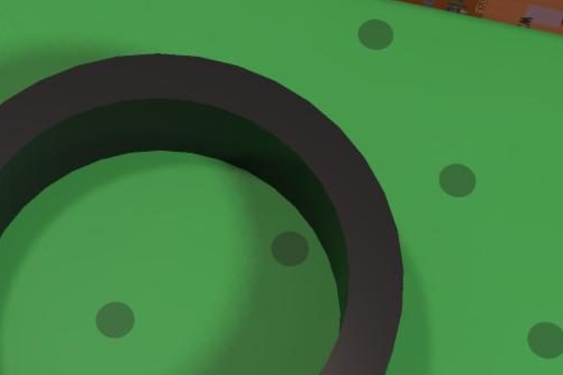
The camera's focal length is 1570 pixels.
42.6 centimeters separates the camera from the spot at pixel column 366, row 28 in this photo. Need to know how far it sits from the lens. 42.6 centimeters
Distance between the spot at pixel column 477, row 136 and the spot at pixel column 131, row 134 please 9.1 centimeters
